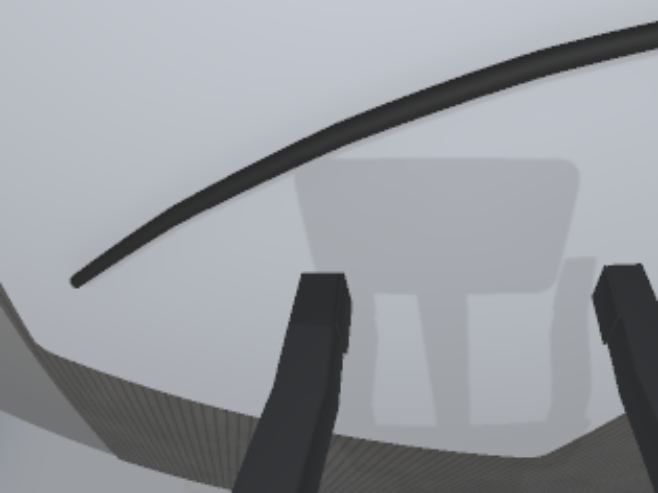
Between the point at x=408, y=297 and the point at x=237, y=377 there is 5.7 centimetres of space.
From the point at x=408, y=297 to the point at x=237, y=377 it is 5.7 centimetres.
